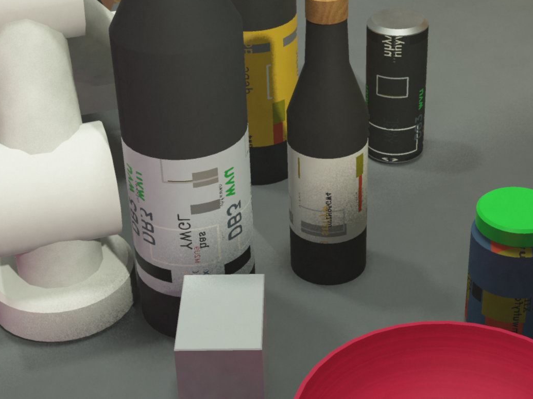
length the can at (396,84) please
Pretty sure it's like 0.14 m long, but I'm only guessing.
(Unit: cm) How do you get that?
Depth ≈ 98.4 cm
Endpoints: (393, 164), (398, 8)
Size in the image = √((398 − 393)² + (164 − 8)²) = 156 px
Focal length ≈ 1110 px
Actual size = depth × size in the image / focal length = 98.4 × 156 / 1110 = 13.8 cm
